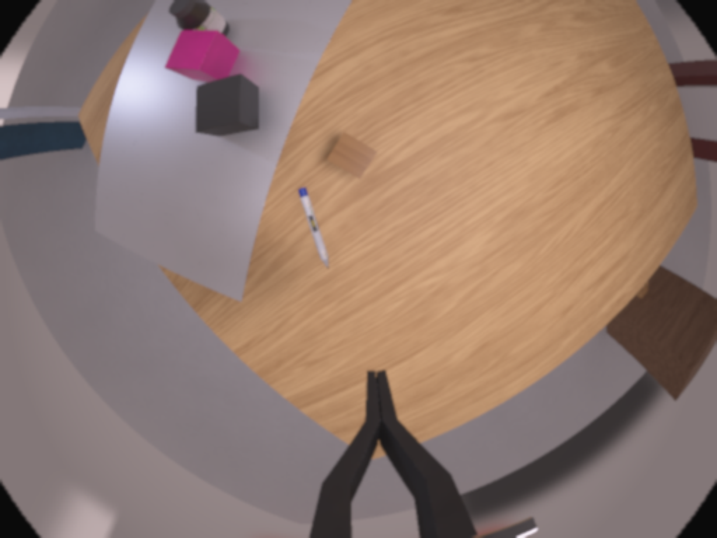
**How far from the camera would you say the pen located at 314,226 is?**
31.5 centimeters

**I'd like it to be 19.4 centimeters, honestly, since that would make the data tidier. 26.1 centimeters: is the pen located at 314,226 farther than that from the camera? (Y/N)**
Y

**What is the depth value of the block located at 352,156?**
25.8 centimeters

